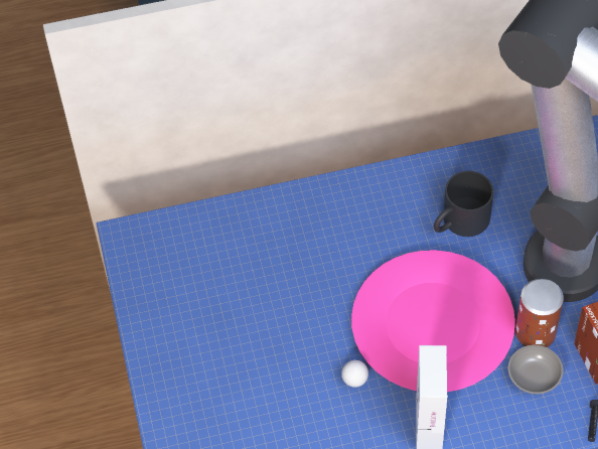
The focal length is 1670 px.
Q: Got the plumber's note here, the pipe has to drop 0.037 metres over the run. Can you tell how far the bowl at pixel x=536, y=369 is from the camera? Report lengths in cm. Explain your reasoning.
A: Actual span ≈ 8.5 cm
Edge pixels: (508, 369), (562, 369)
Span in the image = 562 - 508 = 54 px
Distance from the camera = focal length · actual span / span in the image = 1670 · 8.5 / 54 = 262.9 cm
